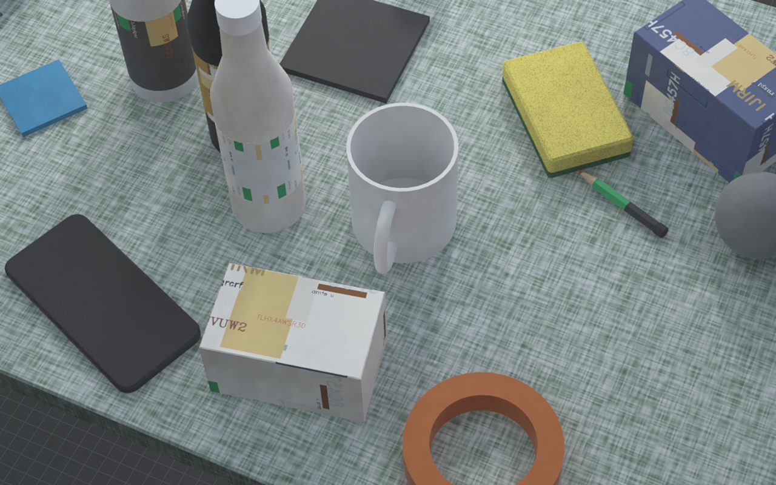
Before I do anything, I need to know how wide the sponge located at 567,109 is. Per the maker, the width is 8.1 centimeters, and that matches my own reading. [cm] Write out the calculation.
True size = 8.1 cm (given)
No estimate is needed, so the answer is 8.1 cm.
